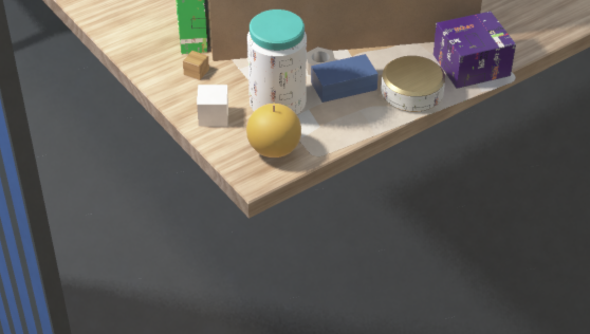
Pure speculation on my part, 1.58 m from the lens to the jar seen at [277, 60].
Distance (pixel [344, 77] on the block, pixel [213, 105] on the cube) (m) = 0.18
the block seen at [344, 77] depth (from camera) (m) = 1.63
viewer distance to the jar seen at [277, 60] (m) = 1.53
